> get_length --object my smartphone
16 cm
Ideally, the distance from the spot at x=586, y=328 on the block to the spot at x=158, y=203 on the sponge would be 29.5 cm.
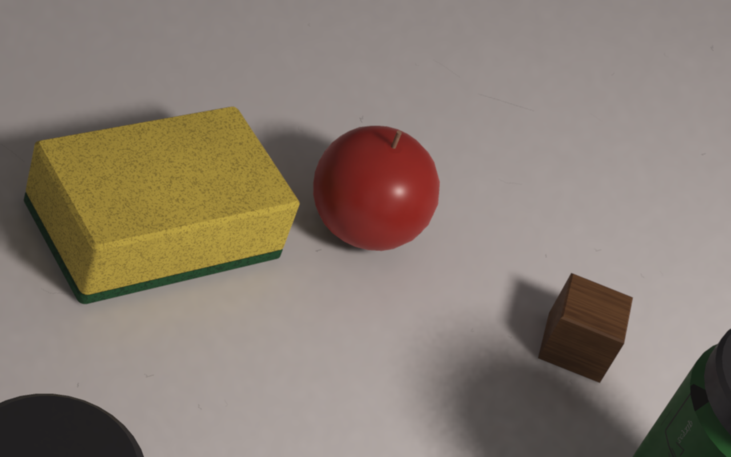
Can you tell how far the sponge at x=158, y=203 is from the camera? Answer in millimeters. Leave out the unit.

774

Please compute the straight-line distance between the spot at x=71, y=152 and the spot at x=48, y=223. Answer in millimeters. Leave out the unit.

36

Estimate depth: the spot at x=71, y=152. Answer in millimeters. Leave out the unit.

781

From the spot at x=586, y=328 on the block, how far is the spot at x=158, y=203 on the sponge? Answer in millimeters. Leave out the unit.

217

